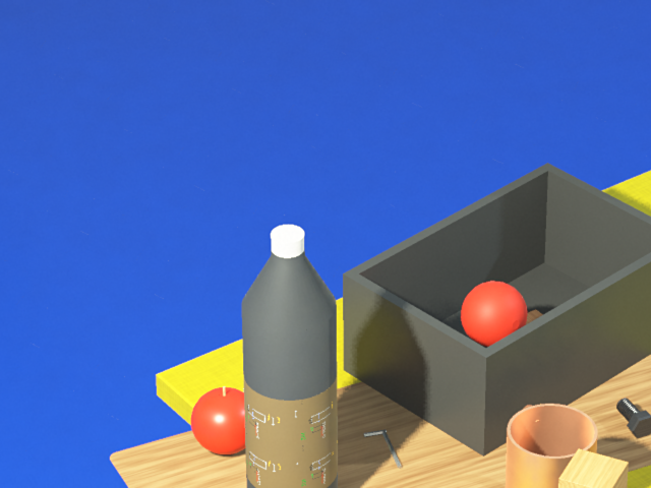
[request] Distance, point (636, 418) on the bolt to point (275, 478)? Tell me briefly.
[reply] It comes to 1.3 ft.
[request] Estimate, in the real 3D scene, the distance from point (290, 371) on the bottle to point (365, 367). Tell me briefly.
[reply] Straight line: 1 ft.
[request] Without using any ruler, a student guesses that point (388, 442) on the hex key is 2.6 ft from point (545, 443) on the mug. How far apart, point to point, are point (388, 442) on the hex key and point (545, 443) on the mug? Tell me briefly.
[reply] Looks like 0.6 ft.
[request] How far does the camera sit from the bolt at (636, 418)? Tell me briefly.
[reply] It's 9.8 ft away.
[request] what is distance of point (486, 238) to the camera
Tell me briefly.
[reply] About 10.4 ft from the camera.
